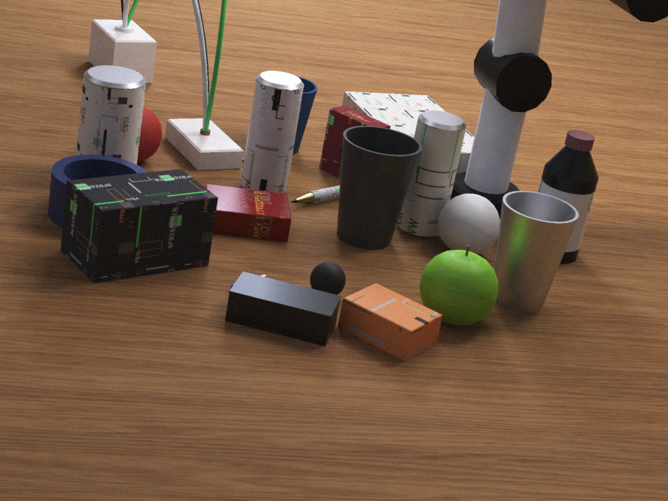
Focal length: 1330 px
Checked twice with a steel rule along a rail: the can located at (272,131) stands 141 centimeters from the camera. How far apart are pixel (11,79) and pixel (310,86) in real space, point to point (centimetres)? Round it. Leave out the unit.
38

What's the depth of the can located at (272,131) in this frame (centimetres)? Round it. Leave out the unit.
141

